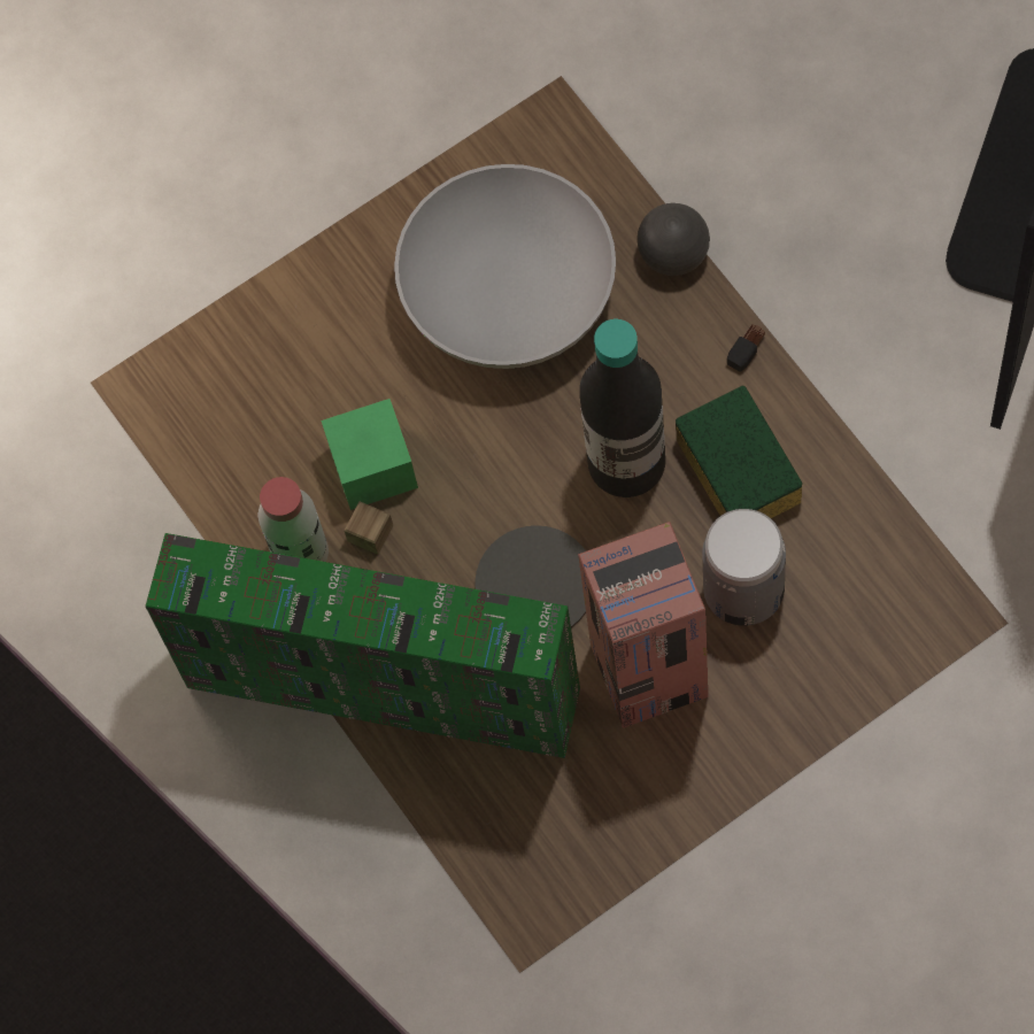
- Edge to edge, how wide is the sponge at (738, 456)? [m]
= 0.07
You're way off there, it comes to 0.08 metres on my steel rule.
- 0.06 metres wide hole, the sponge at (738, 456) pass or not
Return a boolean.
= false
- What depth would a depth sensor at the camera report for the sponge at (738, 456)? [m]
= 2.96
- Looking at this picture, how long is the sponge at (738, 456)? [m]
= 0.12
